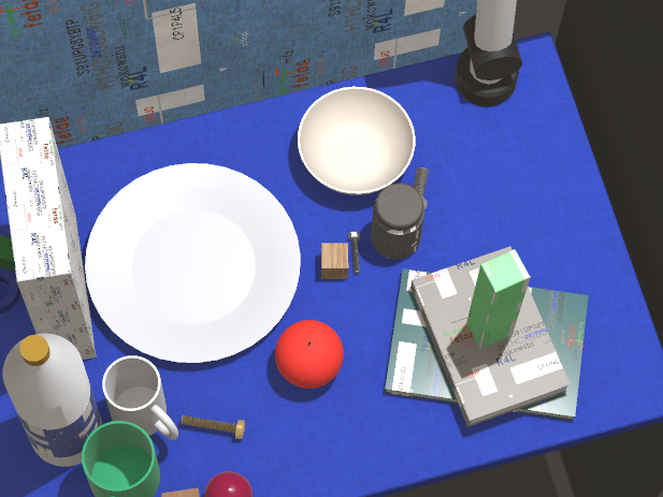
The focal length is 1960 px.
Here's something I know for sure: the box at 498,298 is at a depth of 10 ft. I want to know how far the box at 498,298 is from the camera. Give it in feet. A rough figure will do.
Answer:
The camera is 10 ft from the box at 498,298.
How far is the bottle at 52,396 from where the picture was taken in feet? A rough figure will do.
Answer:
That's 10 ft.
